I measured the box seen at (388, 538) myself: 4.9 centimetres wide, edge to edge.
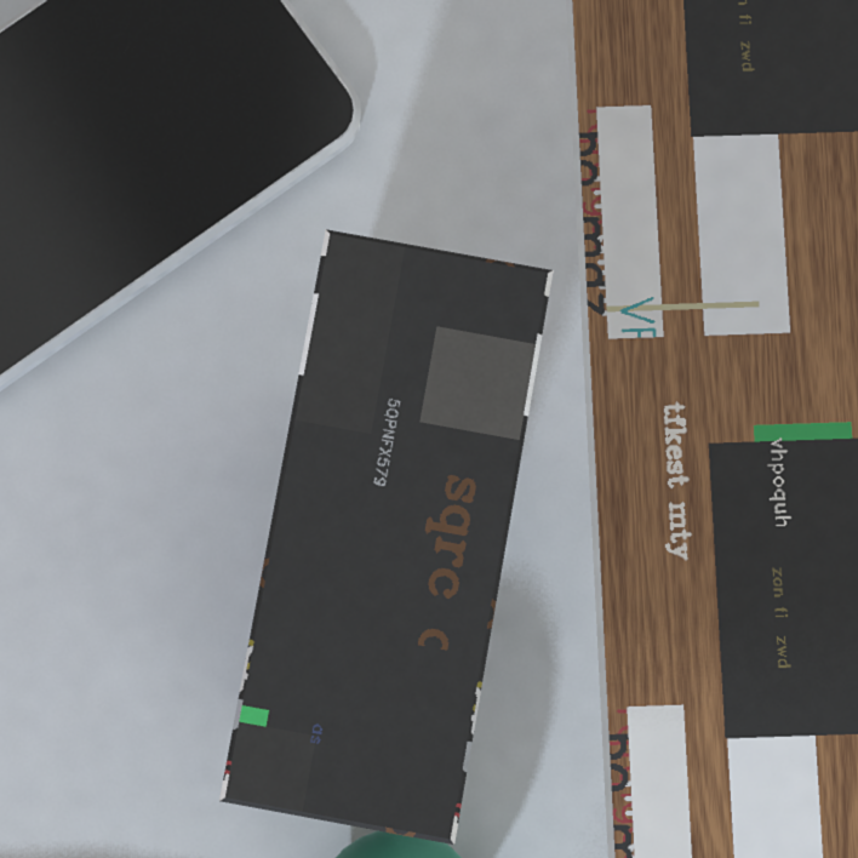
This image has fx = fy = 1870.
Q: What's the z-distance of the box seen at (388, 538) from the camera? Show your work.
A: Real size ≈ 4.9 cm (given)
Endpoints: (273, 515), (503, 557)
Size in the image = √((503 - 273)² + (557 - 515)²) = 234 px
Distance from the camera = focal length × real size / size in the image = 1870 × 4.9 / 234 = 39.2 cm
